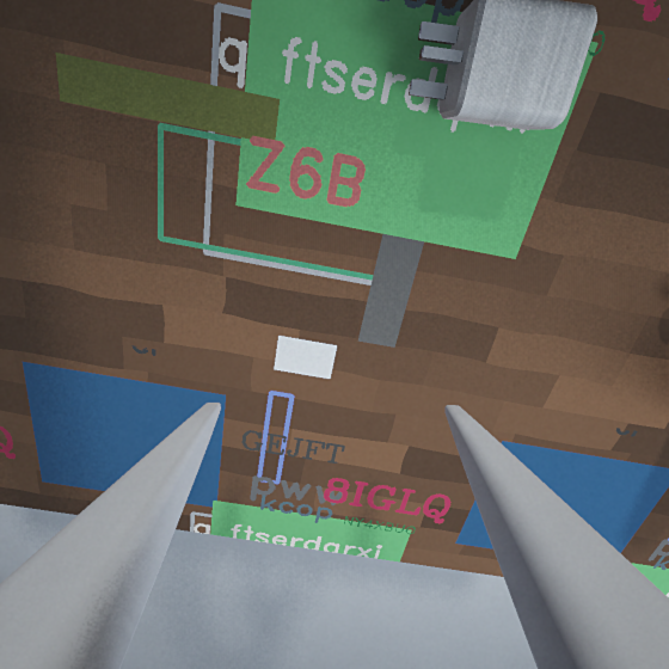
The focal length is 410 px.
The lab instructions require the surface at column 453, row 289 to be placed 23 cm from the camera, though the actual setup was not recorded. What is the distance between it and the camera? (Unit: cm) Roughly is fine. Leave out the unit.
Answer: 25
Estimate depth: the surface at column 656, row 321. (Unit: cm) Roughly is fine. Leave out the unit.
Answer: 26
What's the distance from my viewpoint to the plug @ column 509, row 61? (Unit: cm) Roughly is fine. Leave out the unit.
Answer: 16
